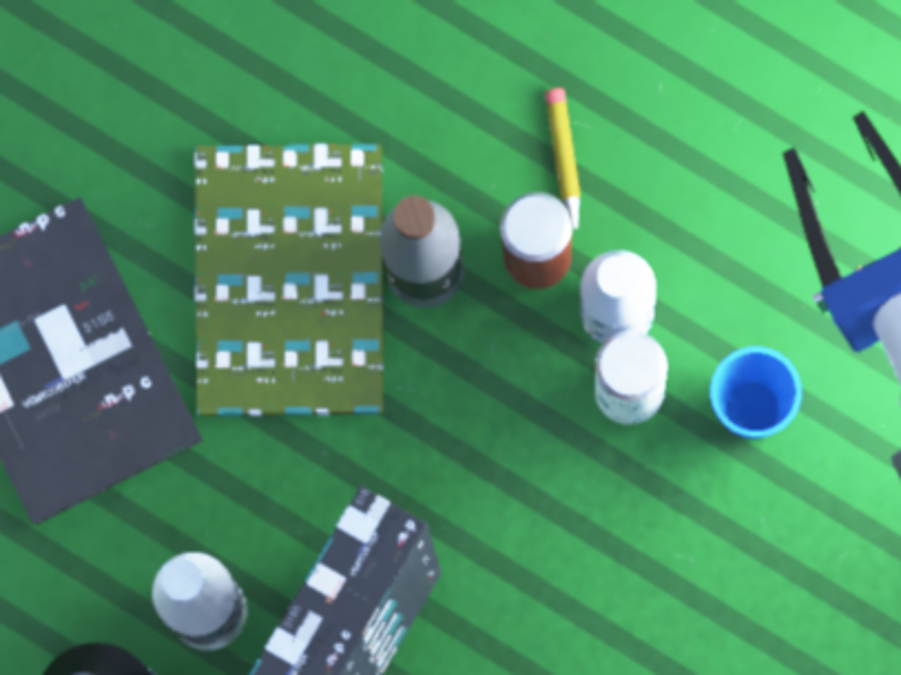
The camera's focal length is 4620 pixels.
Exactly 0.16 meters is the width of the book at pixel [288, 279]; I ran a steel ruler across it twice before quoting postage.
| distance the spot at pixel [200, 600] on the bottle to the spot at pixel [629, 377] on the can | 0.41 meters |
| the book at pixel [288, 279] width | 0.16 meters |
